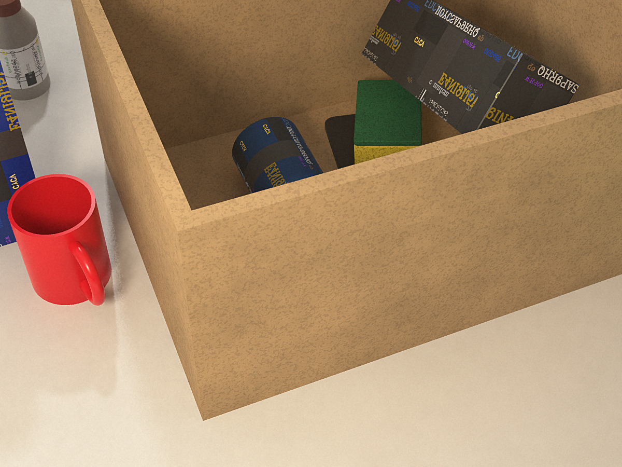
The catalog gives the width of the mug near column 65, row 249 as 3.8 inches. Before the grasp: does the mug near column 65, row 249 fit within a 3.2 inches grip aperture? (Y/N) N
